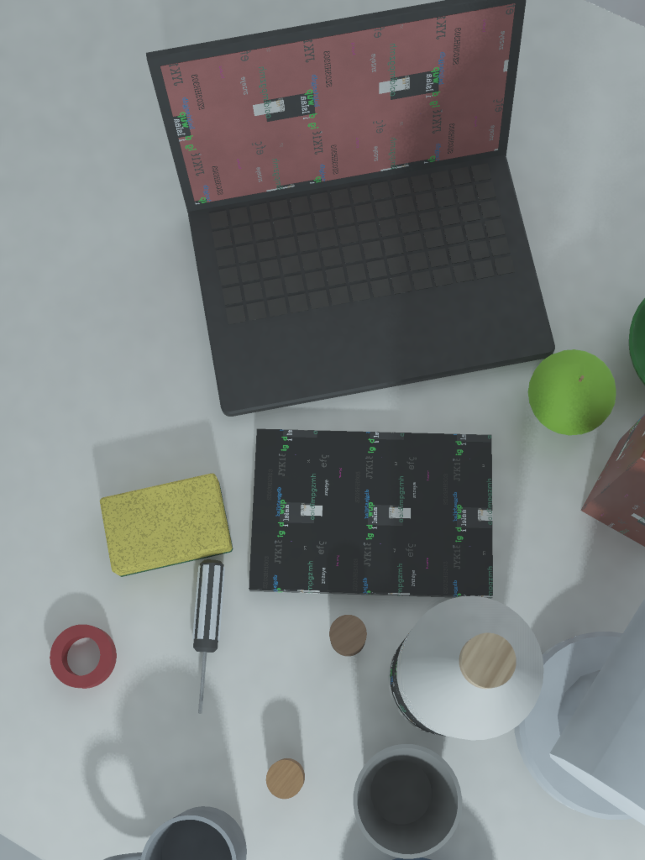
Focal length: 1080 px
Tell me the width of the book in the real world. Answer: Approx. 142 mm
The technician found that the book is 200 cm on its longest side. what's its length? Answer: About 203 mm, going by the photo. Is 200 cm a typo?
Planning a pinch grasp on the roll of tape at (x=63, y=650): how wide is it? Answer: Approx. 54 mm
